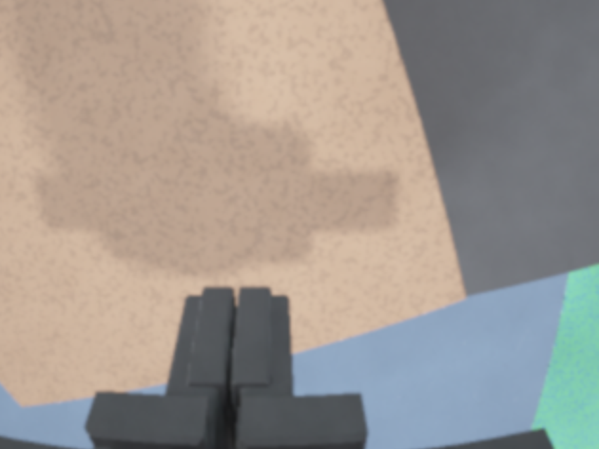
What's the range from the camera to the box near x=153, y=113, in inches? 5.5
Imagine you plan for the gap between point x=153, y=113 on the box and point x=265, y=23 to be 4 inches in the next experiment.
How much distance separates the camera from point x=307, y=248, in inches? 6.5
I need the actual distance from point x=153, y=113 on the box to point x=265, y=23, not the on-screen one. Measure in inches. 1.7
